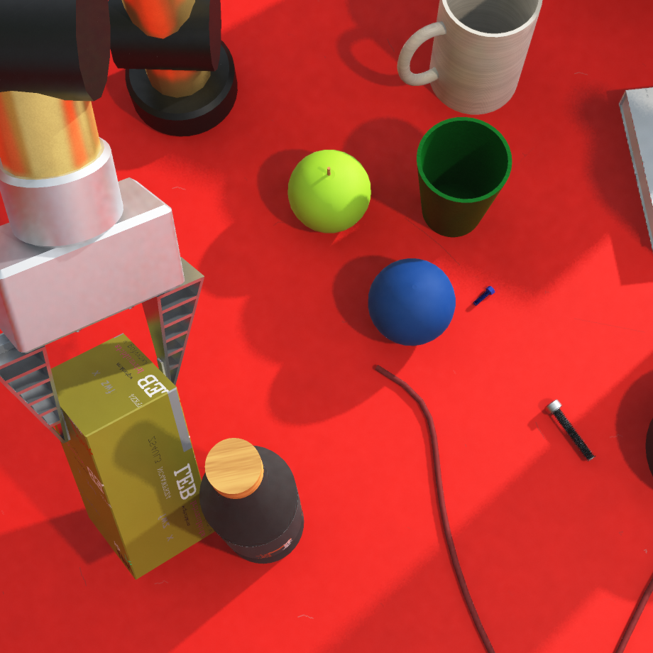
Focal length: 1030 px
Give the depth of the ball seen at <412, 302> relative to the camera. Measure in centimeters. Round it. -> Around 75 centimetres
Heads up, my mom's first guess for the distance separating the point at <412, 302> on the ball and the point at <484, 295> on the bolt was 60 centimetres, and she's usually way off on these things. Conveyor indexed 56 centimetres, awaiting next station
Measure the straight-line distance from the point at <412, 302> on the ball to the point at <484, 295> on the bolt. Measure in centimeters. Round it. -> Around 9 centimetres
